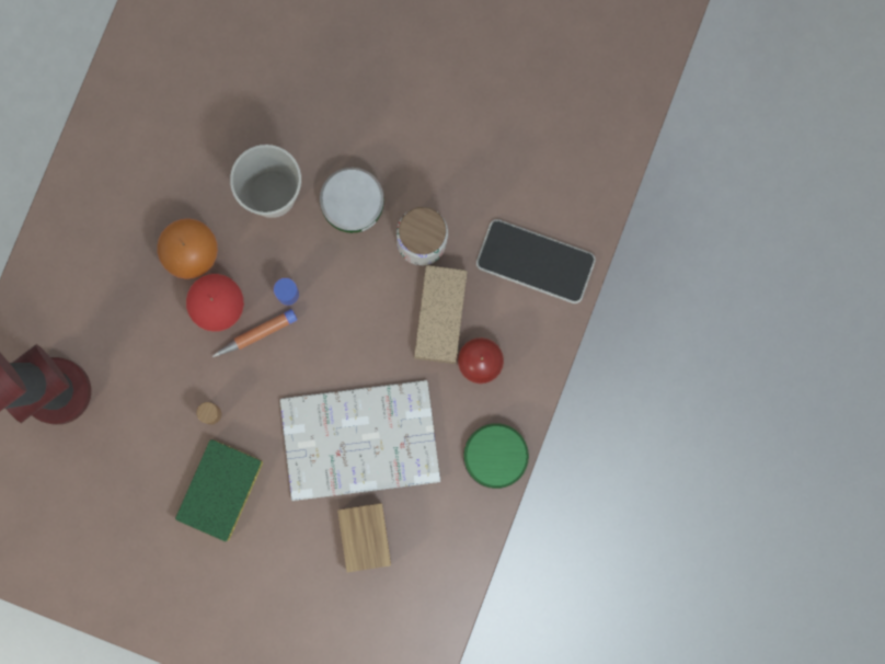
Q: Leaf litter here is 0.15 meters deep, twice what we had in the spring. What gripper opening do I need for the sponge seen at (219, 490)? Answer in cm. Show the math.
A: Depth ≈ 220.7 cm
Endpoints: (192, 478), (245, 502)
Size in the image = sqrt((245 - 192)^2 + (502 - 478)^2) = 58 px
Focal length ≈ 1690 px
True size = depth * size in the image / focal length = 220.7 * 58 / 1690 = 7.6 cm
